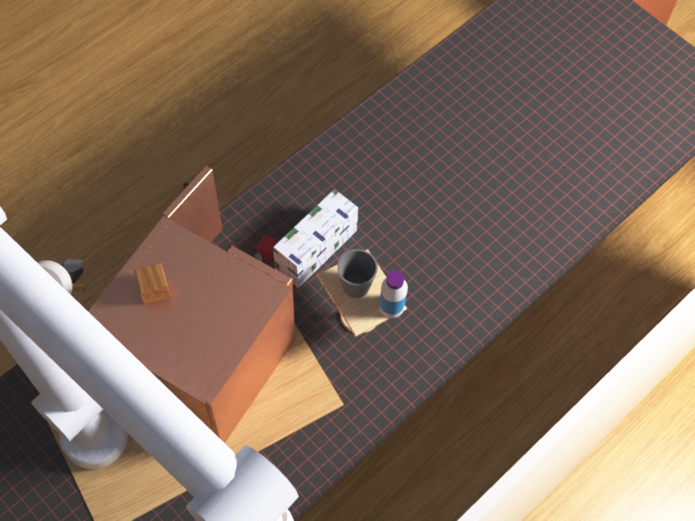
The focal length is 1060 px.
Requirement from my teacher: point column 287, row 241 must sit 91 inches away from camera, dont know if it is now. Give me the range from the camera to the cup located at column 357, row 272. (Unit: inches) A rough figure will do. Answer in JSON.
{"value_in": 75}
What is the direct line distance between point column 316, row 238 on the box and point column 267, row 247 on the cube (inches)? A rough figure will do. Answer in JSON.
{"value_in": 4}
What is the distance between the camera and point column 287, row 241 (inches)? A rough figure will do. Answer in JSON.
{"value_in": 77}
